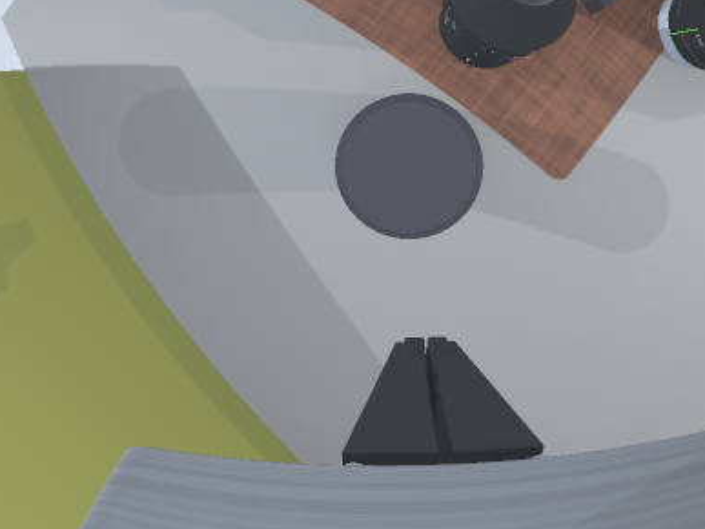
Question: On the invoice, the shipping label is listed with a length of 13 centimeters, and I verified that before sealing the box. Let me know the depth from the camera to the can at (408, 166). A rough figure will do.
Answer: 18 centimeters

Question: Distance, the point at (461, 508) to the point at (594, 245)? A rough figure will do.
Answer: 30 centimeters

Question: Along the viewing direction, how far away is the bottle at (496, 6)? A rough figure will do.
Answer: 16 centimeters

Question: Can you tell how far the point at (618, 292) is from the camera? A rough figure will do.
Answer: 31 centimeters

